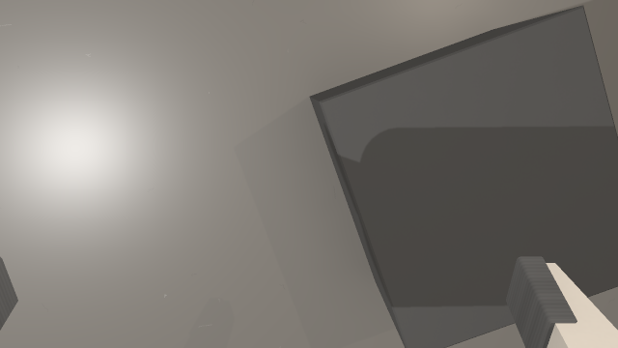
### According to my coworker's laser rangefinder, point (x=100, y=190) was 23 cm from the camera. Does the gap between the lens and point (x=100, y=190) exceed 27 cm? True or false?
False.

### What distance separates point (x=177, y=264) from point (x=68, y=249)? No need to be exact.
5 cm.

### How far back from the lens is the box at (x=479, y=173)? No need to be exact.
16 cm.

